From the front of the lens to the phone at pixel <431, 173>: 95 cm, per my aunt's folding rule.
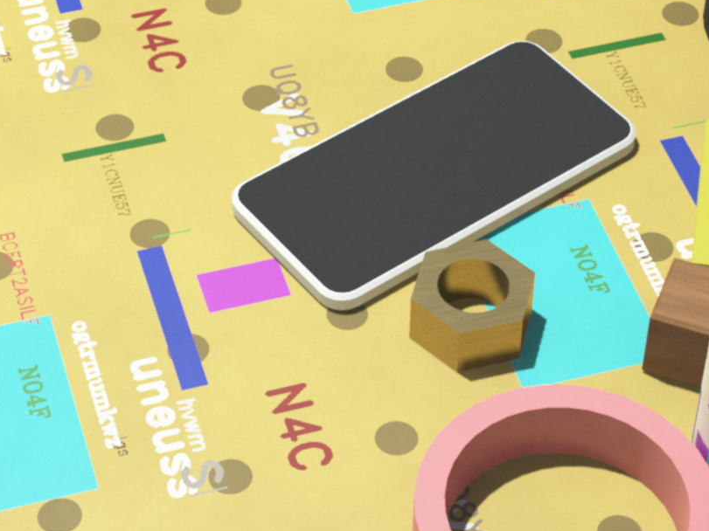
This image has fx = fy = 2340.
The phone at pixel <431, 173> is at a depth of 95 cm.
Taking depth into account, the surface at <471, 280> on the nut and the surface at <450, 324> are 4 cm apart.
